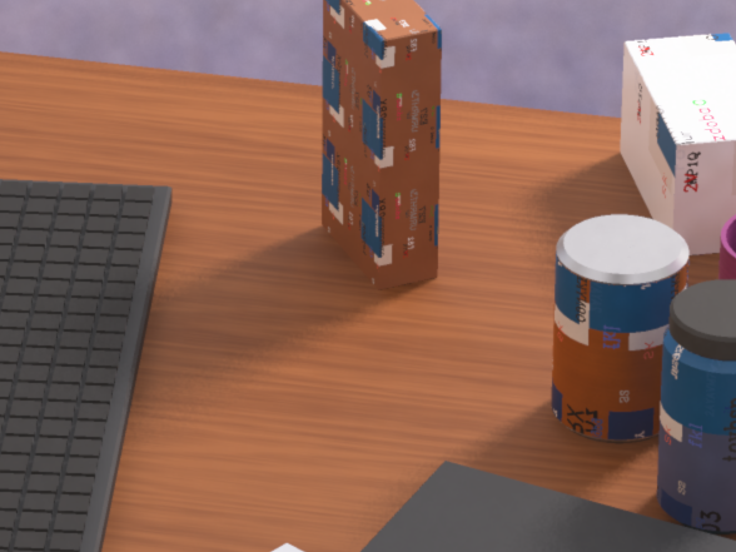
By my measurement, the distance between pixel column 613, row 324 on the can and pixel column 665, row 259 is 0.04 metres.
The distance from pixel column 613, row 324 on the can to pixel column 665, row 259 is 0.04 metres.
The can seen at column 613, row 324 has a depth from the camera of 2.63 metres.
